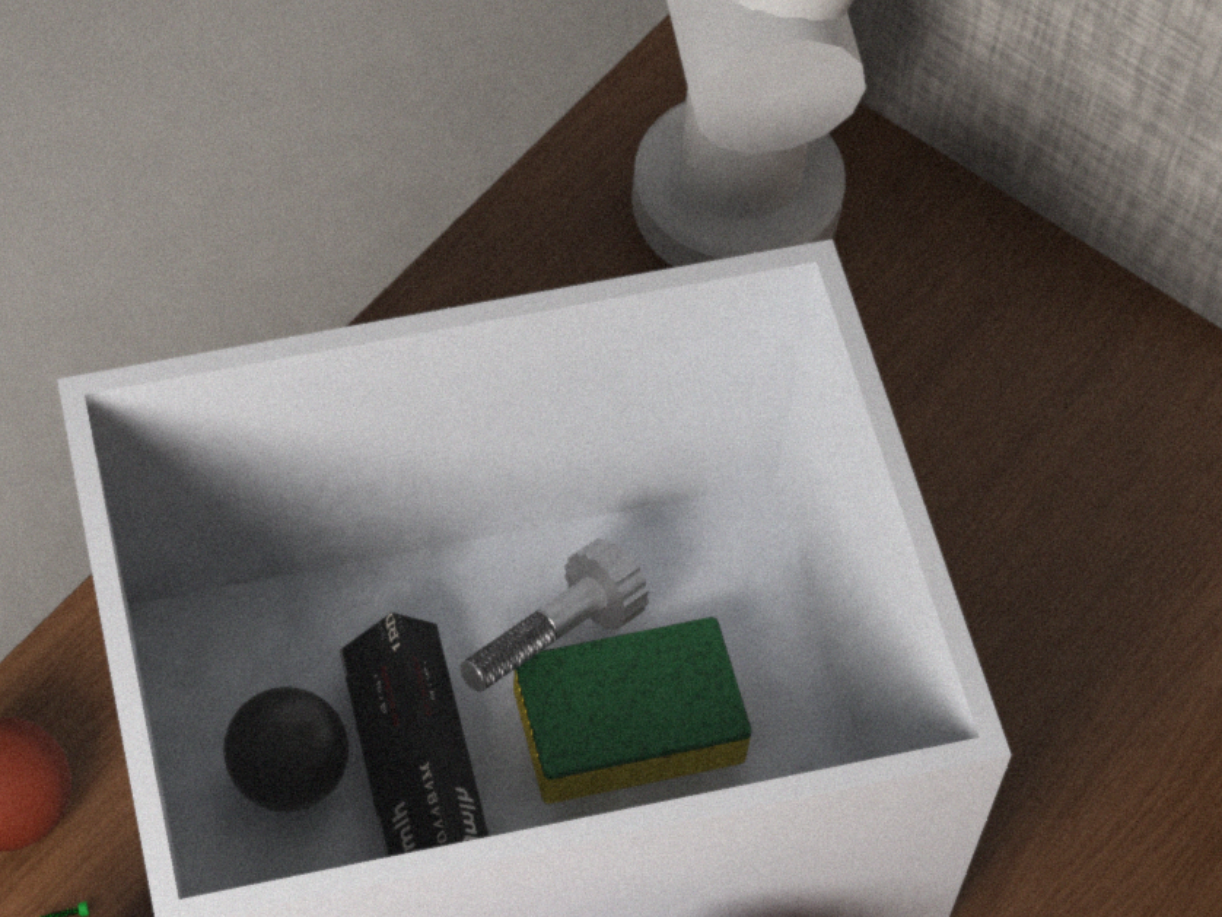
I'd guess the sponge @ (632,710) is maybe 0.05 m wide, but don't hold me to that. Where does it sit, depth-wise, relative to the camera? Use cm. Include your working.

True size ≈ 8.1 cm
Edges: (617, 636), (647, 782)
Size in pixels = √((647 - 617)² + (782 - 636)²) = 149 px
Focal length ≈ 2890 px
Distance = focal length × true size / size in pixels = 2890 × 8.1 / 149 = 157.1 cm
